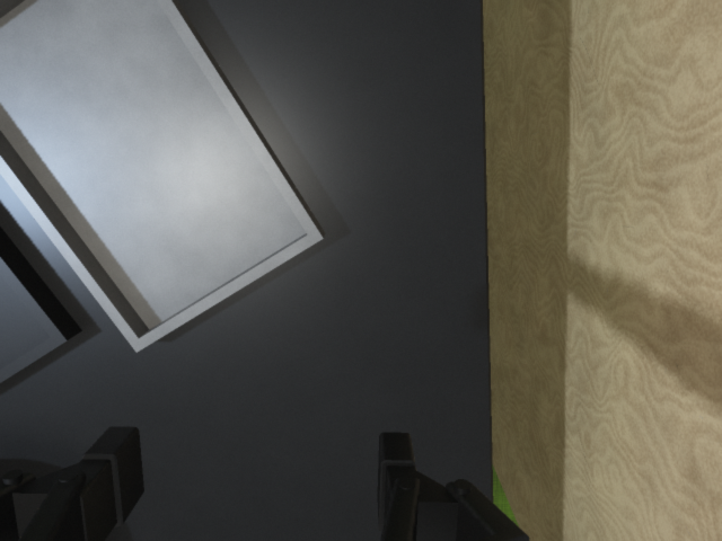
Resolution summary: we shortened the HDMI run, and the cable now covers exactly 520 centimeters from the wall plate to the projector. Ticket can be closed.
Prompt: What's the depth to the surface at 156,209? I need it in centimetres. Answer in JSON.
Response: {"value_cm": 32}

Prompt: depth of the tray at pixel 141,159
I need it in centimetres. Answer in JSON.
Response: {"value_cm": 31.3}

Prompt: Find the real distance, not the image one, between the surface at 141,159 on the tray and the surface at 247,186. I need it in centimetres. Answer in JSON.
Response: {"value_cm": 6.6}

